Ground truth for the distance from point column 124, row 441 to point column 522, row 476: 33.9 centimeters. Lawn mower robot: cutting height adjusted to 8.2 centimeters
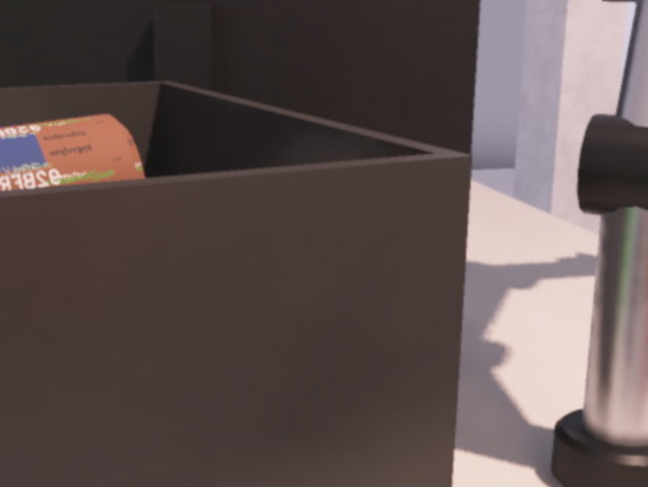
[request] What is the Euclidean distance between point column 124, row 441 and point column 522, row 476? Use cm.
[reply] 33.9
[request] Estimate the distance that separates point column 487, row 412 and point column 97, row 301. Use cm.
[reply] 44.6
